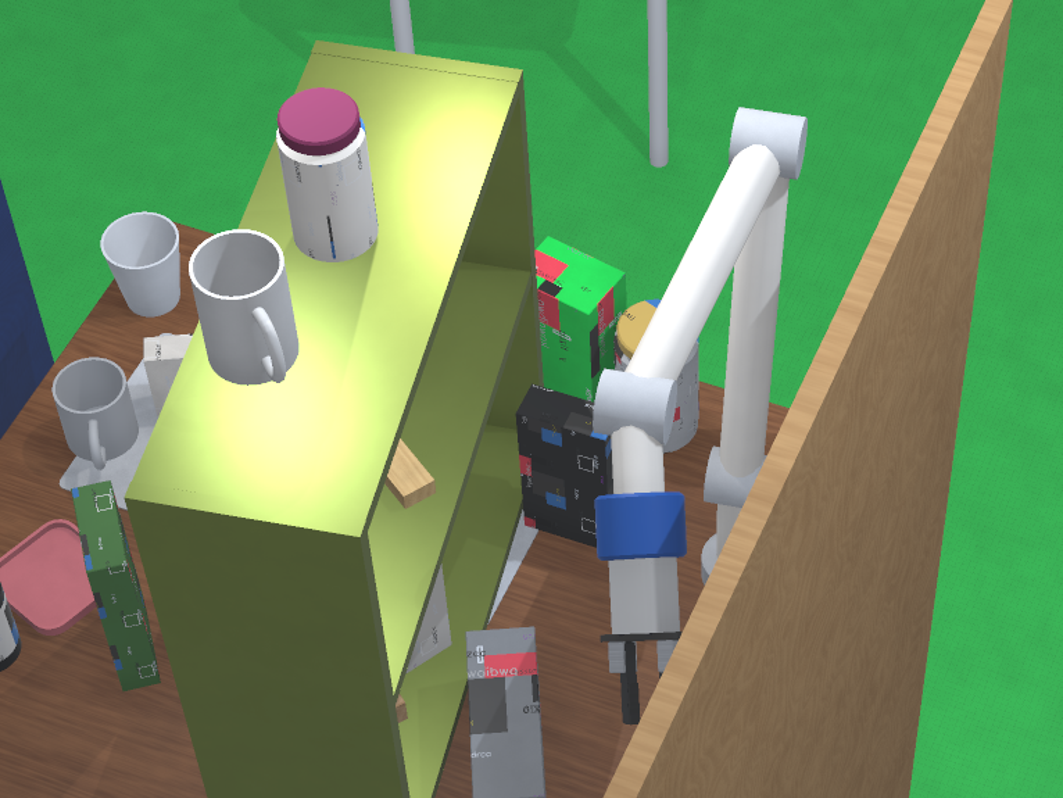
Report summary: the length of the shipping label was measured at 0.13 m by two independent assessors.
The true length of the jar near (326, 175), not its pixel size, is 0.14 m.
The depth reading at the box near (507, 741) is 2.33 m.
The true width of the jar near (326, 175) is 0.07 m.
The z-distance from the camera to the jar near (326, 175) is 2.05 m.
